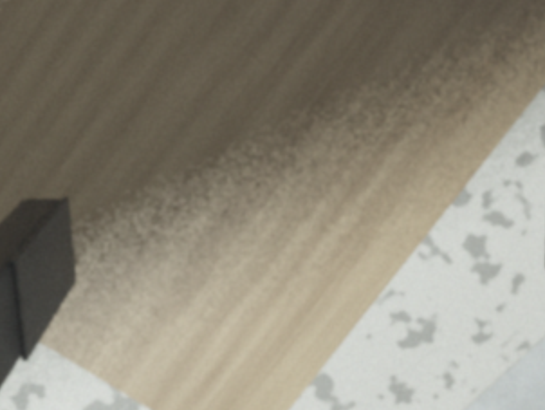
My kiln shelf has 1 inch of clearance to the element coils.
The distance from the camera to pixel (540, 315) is 10 inches.
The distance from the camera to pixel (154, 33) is 9 inches.
